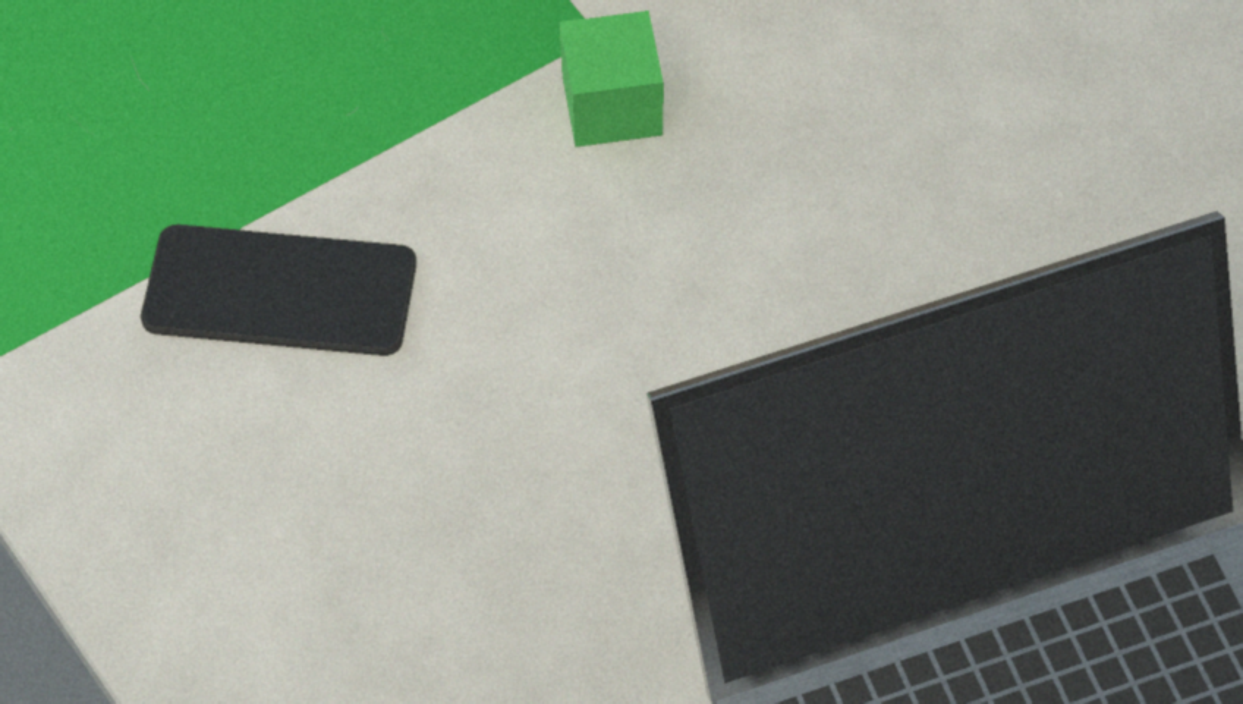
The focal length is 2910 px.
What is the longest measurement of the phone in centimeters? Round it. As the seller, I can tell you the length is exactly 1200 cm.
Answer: About 15 cm, going by the photo. Is 1200 cm a typo?
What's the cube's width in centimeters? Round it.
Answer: 6 cm
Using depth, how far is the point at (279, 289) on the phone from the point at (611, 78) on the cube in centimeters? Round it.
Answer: 23 cm
